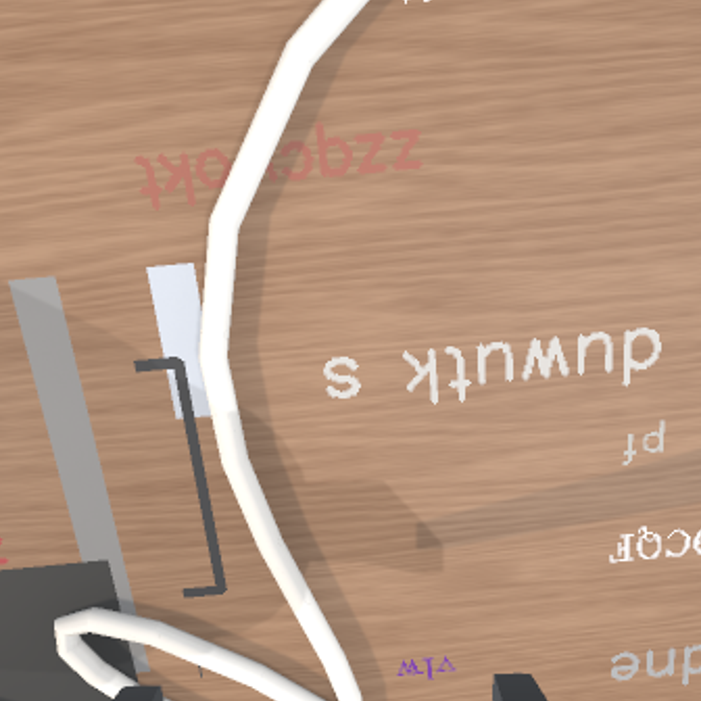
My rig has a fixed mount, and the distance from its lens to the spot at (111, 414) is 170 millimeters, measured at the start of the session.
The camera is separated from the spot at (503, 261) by 162 millimeters.
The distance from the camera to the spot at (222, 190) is 156 millimeters.
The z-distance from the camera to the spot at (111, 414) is 170 millimeters.
